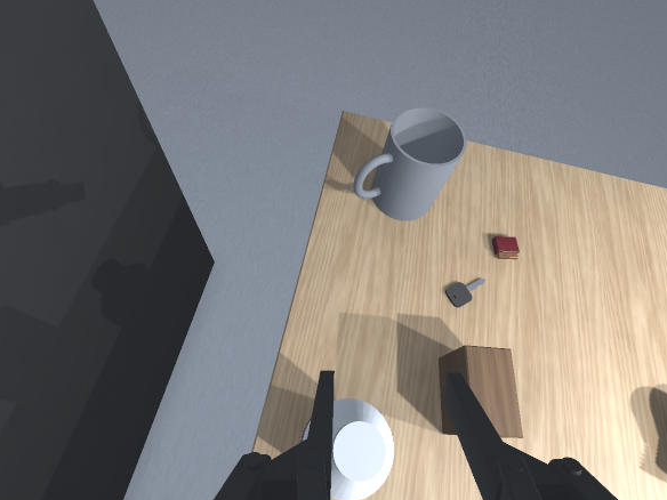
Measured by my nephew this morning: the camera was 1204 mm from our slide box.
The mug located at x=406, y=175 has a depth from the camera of 380 mm.
